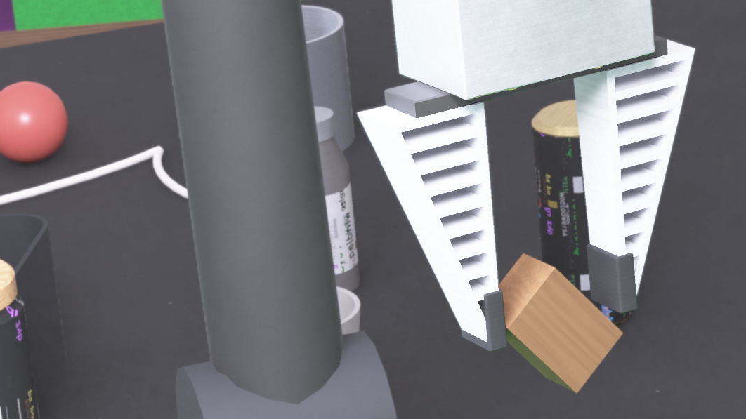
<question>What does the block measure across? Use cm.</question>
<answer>3</answer>
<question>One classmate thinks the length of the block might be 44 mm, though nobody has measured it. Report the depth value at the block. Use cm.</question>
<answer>114</answer>
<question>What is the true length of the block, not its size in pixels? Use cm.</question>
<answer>4.5</answer>
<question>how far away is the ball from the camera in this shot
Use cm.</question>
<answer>231.4</answer>
